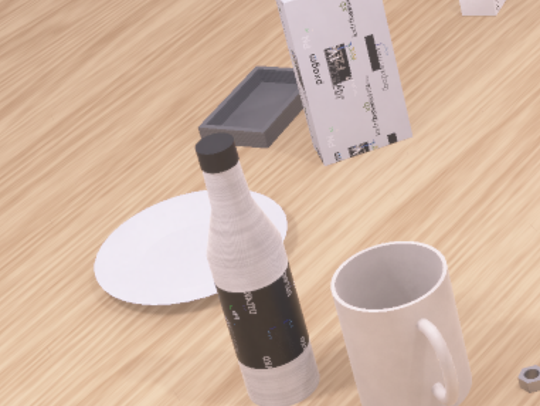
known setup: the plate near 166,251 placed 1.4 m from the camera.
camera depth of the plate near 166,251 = 1.4 m
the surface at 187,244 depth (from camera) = 1.4 m
